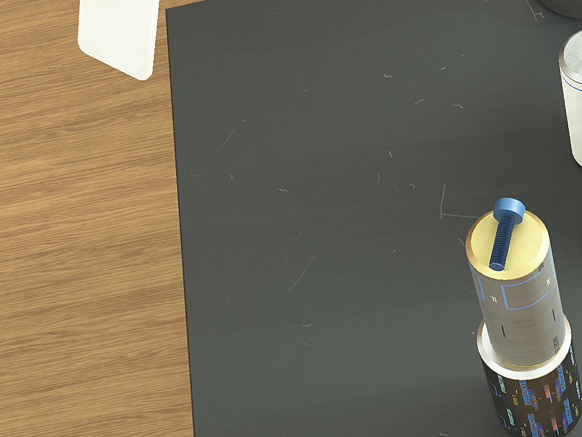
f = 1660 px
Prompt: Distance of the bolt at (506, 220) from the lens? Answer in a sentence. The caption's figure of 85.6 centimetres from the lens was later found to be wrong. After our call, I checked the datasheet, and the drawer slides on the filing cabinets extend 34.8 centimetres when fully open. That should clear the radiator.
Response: Its depth is about 104.7 centimetres.

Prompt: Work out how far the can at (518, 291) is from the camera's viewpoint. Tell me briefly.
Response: Maybe 105.9 centimetres.

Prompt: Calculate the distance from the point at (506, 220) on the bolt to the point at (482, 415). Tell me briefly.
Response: approx 27.4 centimetres

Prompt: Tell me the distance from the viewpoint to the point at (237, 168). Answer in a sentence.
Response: The depth is 144.6 centimetres.

